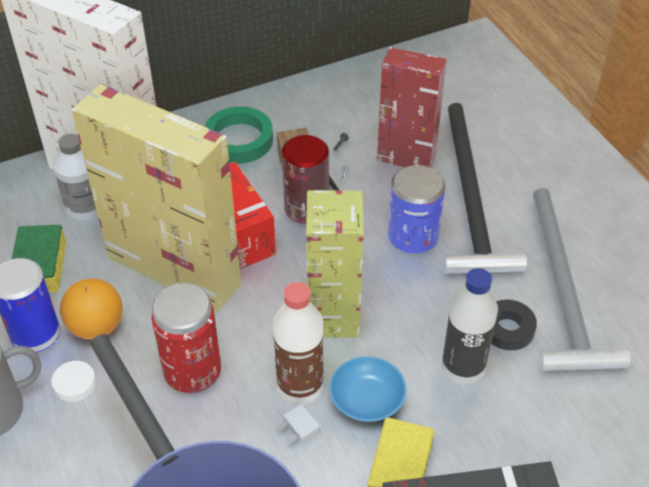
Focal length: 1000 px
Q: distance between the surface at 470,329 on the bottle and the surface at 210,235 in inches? 13.3
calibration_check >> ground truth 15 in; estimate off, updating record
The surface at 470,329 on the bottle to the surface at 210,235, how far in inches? 15
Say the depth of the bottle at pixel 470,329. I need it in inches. 52.7
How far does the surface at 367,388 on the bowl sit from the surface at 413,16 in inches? 36.2
